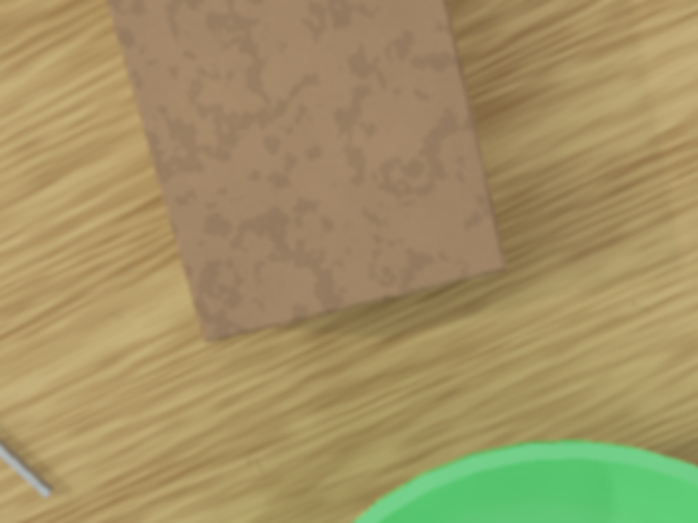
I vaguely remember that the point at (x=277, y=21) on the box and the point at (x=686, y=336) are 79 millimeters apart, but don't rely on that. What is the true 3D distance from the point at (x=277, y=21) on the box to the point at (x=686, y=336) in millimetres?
106 millimeters
